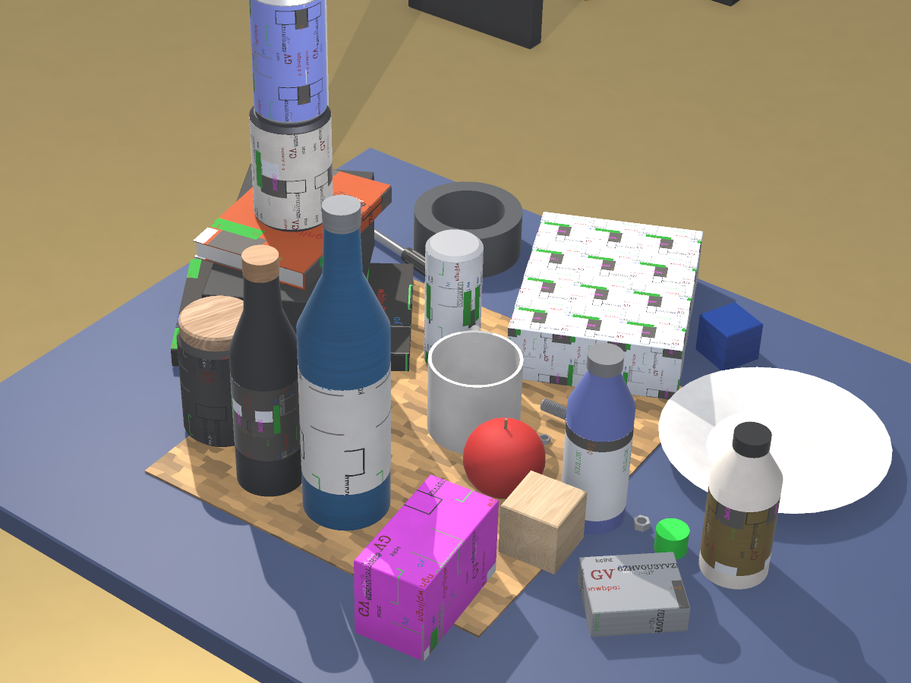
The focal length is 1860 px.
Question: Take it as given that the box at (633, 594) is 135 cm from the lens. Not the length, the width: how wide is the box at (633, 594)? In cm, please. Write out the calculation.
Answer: Depth = 135.0 cm (from the question)
Edge pixels: (582, 597), (685, 591)
Size in the image = sqrt((685 - 582)^2 + (597 - 591)^2) = 103 px
Physical size = depth * size in the image / focal length = 135.0 * 103 / 1860 = 7.5 cm
